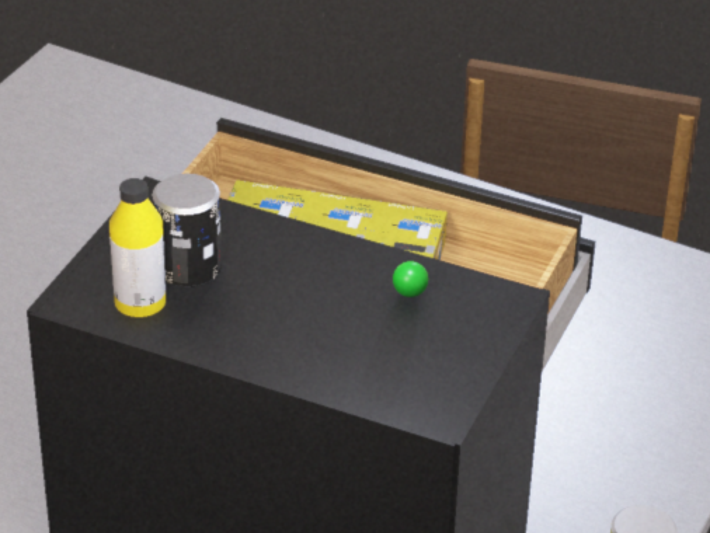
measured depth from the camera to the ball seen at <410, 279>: 2.34 m
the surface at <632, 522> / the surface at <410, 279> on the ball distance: 0.57 m
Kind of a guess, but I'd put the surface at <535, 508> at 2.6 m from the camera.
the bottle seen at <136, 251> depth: 2.27 m
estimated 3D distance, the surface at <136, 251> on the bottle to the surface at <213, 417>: 0.2 m
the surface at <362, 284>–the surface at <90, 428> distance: 0.35 m
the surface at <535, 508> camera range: 2.77 m
